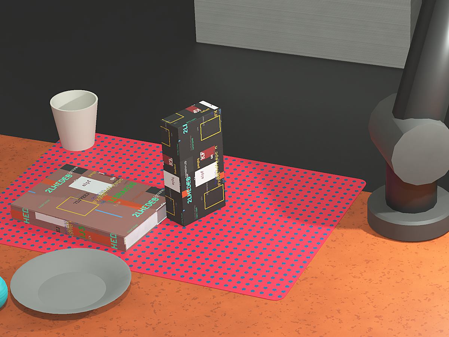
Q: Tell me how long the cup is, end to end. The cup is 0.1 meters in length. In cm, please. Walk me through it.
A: Actual span = 10.0 cm (from the question)
There's nothing to calculate: the length is 10.0 cm.
